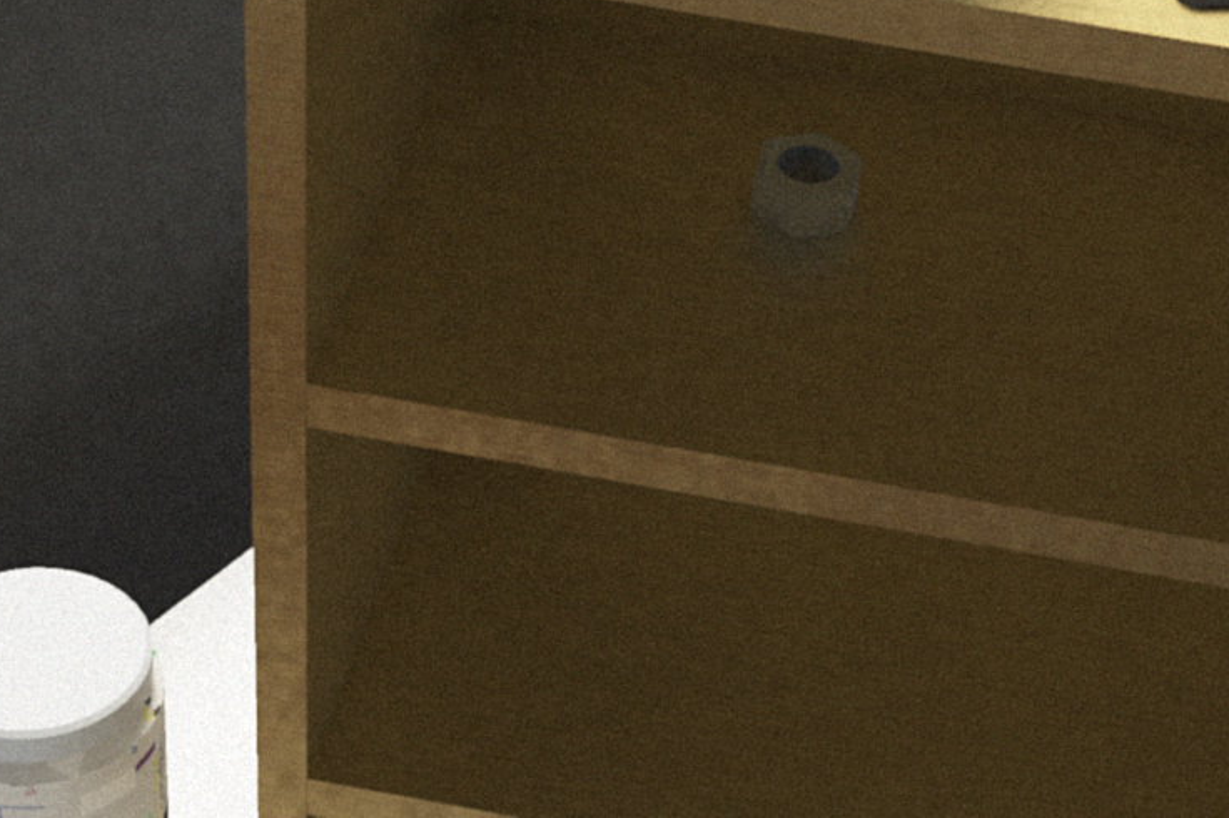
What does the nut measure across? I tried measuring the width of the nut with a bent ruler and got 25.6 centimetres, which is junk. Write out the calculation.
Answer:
Distance ≈ 88.4 cm
Edge pixels: (756, 179), (855, 191)
Size in pixels = √((855 - 756)² + (191 - 179)²) = 100 px
Focal length ≈ 3430 px
Physical size = distance · size in pixels / focal length = 88.4 · 100 / 3430 = 2.6 cm
